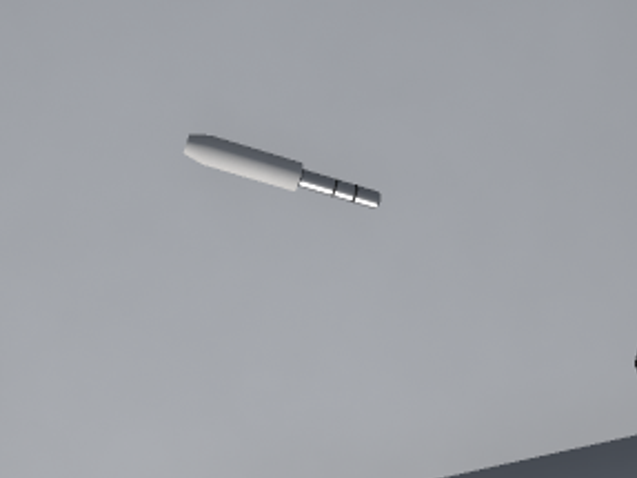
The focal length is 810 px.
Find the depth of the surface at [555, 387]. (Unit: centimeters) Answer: Somewhere near 31.9 cm.
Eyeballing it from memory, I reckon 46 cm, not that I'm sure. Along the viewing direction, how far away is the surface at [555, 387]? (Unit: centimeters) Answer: Its depth is about 31.9 cm.
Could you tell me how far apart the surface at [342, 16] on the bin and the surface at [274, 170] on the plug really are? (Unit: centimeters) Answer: 5.8 cm or so.
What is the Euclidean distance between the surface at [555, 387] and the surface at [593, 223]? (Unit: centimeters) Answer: They're about 6.6 cm apart.
